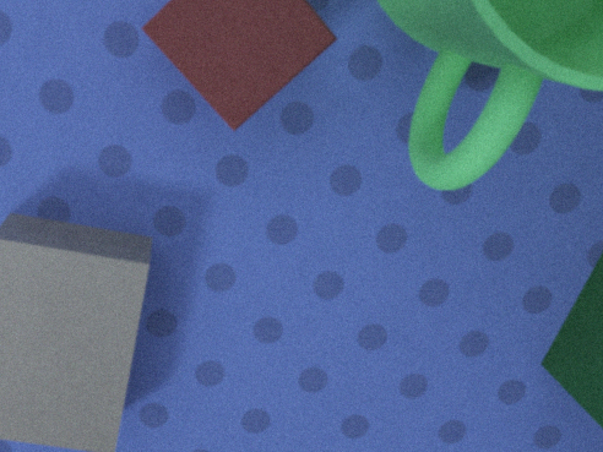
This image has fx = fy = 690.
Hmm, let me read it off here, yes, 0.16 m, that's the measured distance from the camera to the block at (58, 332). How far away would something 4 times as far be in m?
0.64
